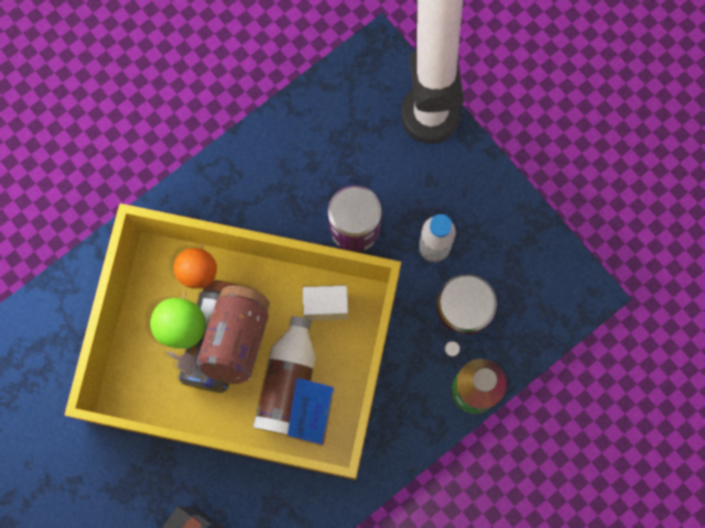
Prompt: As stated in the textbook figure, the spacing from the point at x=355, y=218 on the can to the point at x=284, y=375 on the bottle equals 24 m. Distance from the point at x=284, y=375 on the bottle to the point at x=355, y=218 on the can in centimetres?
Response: About 24 centimetres, going by the photo. Is 24 m a typo?

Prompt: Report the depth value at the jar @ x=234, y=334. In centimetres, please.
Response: approx. 158 centimetres

